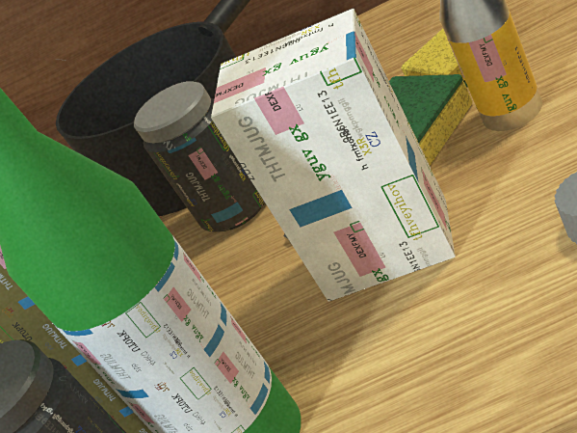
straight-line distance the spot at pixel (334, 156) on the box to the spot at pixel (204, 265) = 21.8 centimeters
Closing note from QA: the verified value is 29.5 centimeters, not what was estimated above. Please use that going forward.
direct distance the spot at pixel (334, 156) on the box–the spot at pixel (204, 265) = 29.5 centimeters
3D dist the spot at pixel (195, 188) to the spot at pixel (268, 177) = 23.1 centimeters
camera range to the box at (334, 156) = 77.8 centimeters
